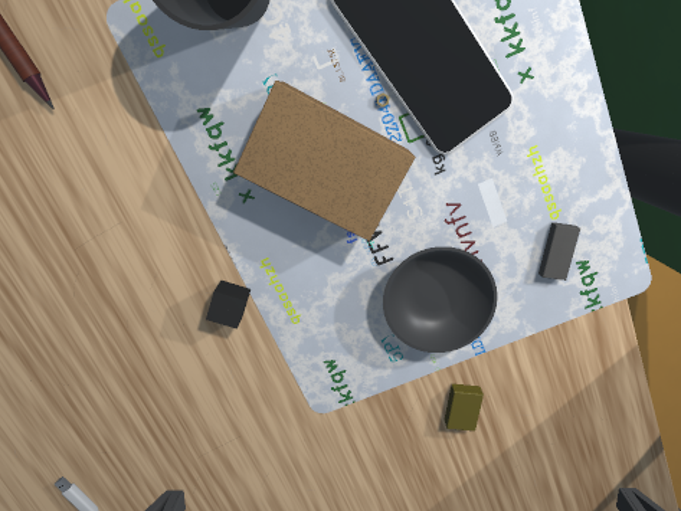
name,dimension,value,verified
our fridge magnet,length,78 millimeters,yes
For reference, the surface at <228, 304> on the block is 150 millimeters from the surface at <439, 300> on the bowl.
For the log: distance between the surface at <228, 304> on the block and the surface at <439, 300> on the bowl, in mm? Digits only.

150

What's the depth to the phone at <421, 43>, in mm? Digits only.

332

